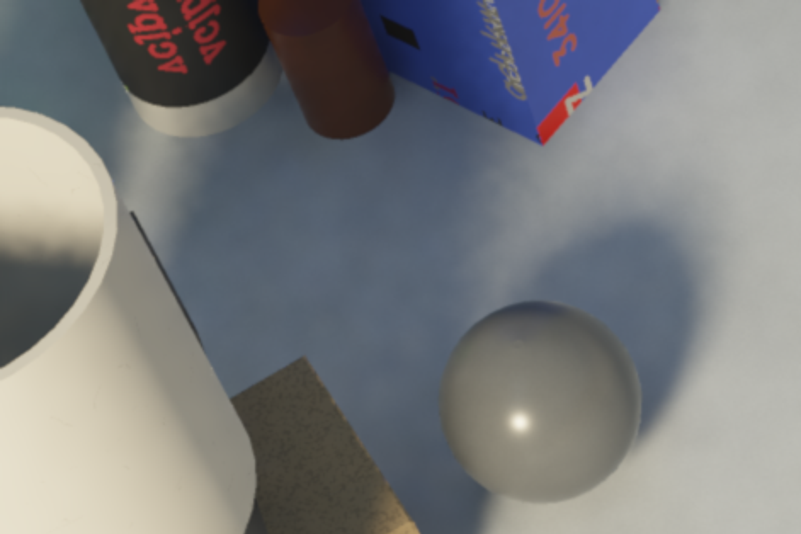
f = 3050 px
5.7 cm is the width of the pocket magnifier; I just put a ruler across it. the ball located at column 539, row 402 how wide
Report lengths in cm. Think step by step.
Distance ~ 83.6 cm
Opposite edges: (468, 473), (611, 330)
Size in pixels = sqrt((611 - 468)**2 + (473 - 330)**2) = 202 px
Real size = distance * size in pixels / focal length = 83.6 * 202 / 3050 = 5.5 cm
